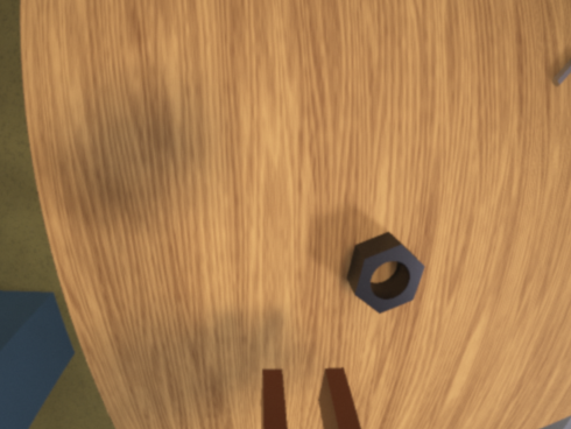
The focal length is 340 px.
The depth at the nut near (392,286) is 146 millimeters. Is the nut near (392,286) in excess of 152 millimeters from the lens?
no
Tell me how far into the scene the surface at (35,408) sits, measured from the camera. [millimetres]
634 millimeters
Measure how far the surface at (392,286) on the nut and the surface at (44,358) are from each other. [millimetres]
1006 millimeters
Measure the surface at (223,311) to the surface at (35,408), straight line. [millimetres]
932 millimeters
